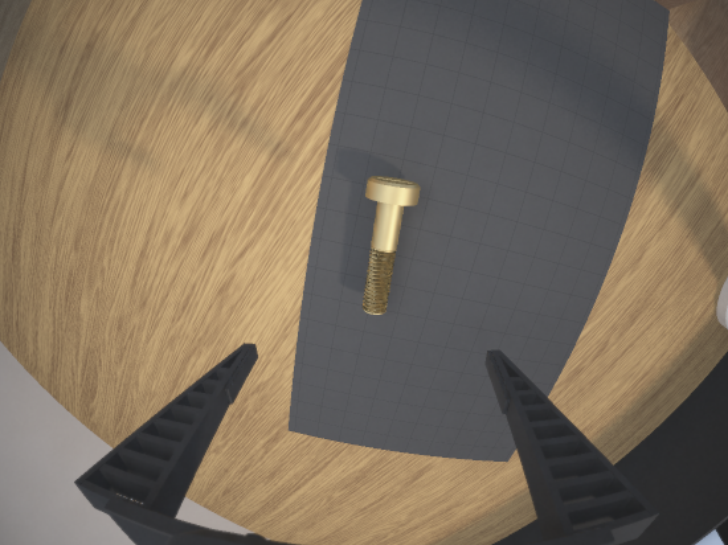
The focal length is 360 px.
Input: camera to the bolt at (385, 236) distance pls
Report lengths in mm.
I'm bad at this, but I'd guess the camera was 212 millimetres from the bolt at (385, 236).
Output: About 253 millimetres
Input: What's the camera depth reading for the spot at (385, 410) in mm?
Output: About 350 millimetres
